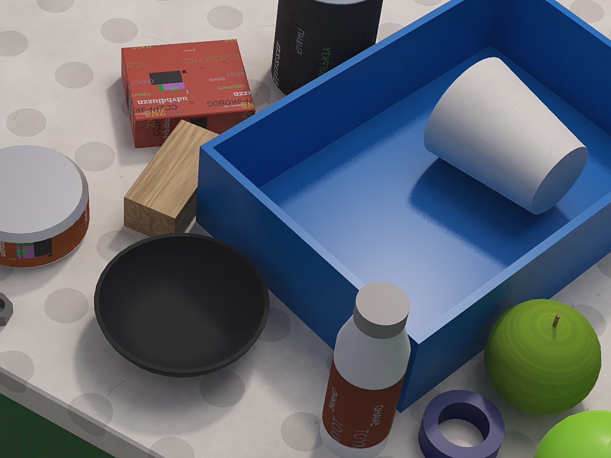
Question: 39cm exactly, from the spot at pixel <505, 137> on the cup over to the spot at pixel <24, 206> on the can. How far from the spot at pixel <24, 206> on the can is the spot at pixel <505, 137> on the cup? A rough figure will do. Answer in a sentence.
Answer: I get 39cm.

